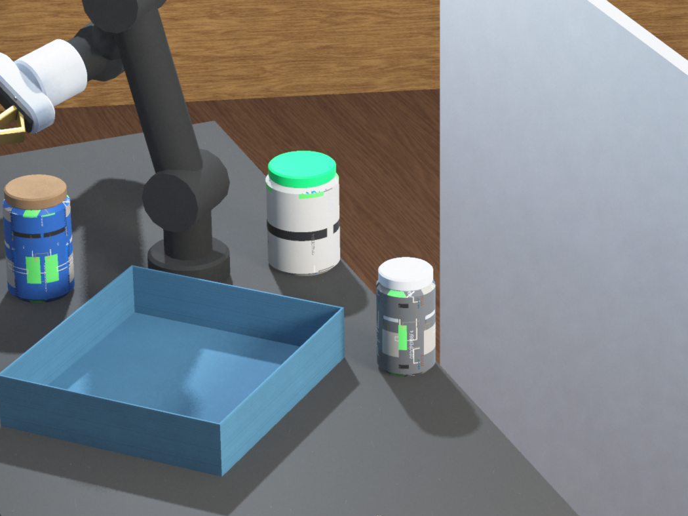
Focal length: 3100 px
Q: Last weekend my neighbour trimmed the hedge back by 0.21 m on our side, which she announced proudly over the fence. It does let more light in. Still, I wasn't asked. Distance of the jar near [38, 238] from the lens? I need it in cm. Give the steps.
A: True size: about 15.1 cm
Edges: (34, 174), (42, 302)
Size in the image = sqrt((42 - 34)^2 + (302 - 174)^2) = 128 px
Depth = focal length * true size / size in the image = 3100 * 15.1 / 128 = 365.7 cm
